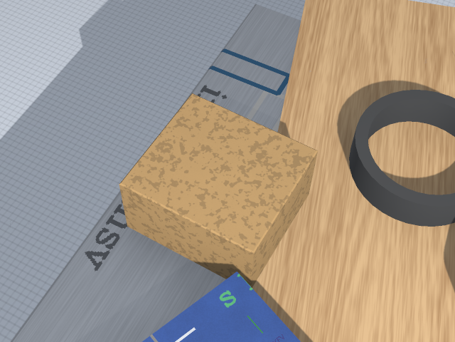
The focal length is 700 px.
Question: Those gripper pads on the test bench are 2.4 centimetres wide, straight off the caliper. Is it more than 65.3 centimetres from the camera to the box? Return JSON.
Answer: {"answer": false}

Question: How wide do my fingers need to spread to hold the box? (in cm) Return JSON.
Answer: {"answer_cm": 9.8}

